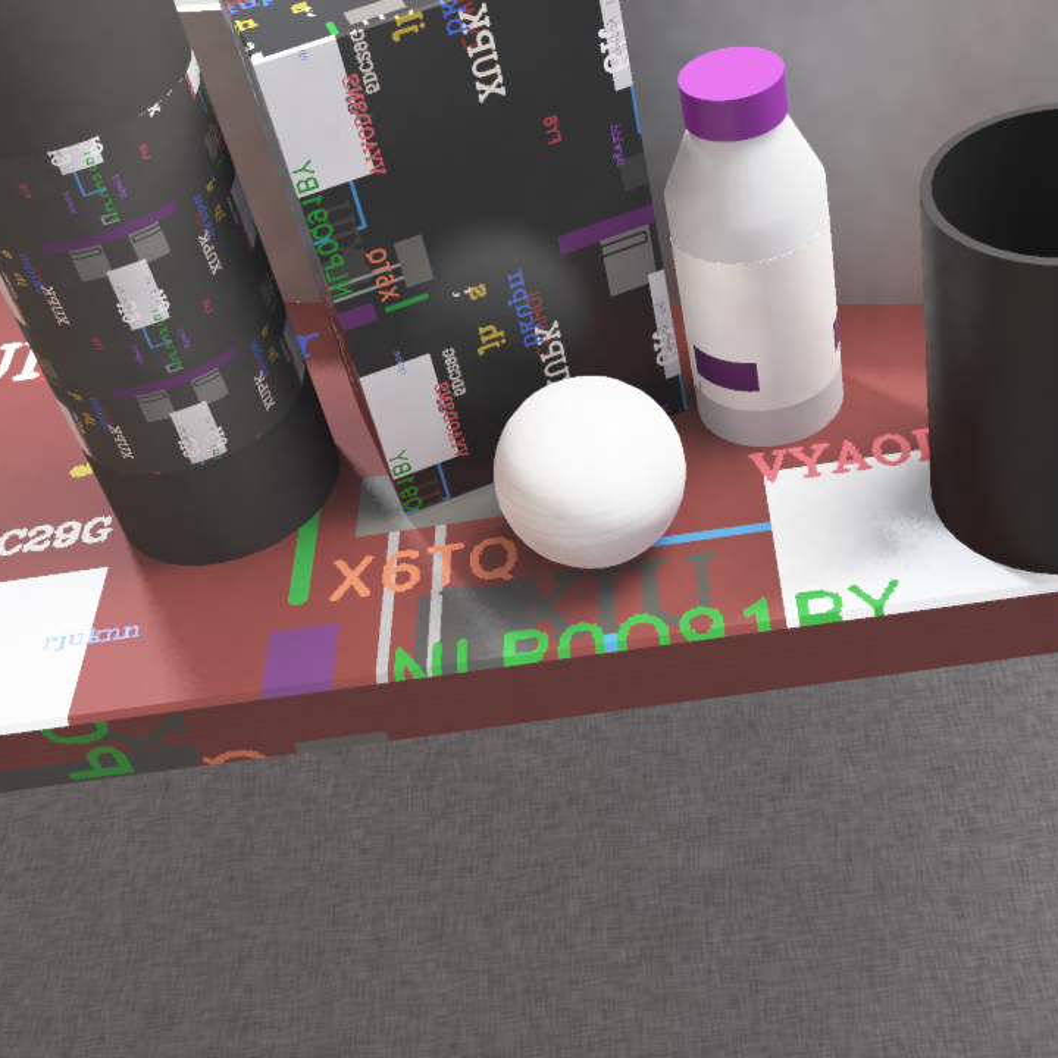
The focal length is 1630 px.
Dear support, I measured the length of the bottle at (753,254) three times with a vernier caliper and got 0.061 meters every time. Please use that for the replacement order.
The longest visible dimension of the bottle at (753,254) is 0.061 meters.
